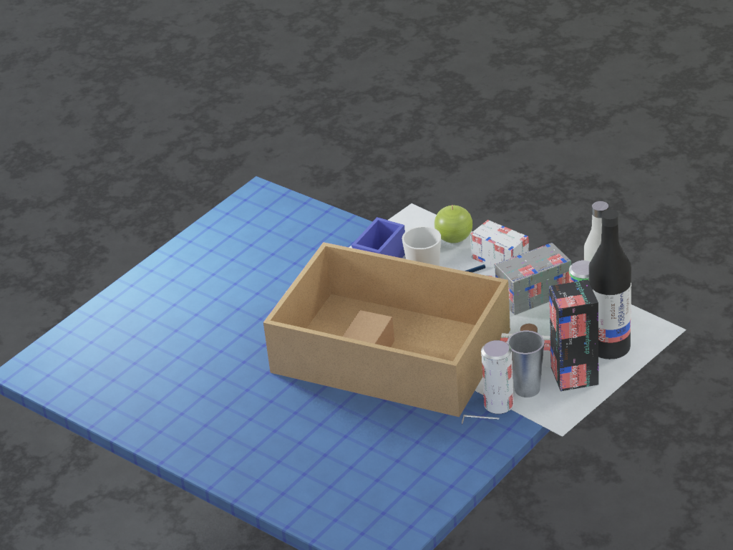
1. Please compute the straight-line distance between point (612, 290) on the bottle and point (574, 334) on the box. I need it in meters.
0.11
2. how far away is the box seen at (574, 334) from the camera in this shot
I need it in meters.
3.31
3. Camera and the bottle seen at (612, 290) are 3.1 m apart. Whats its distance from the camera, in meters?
3.1
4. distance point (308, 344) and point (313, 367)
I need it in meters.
0.05
